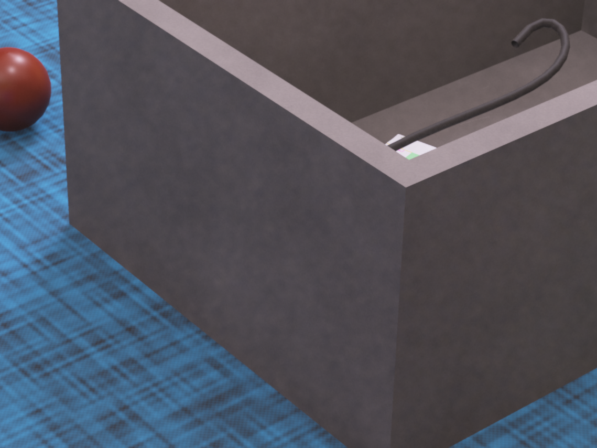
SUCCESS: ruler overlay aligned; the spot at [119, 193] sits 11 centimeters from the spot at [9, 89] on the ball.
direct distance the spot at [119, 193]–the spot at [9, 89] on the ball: 11 centimeters
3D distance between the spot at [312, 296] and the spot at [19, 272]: 16 centimeters
